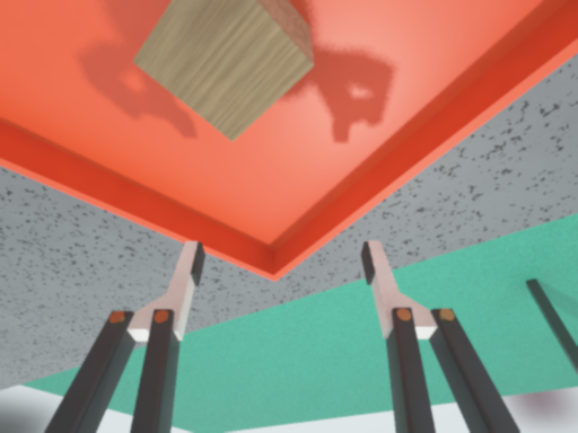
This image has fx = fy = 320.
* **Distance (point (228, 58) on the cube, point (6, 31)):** 4.2 inches.
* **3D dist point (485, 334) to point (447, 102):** 111.8 inches.
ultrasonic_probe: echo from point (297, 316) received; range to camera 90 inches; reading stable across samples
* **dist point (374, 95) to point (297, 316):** 89.4 inches.
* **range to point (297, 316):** 90 inches.
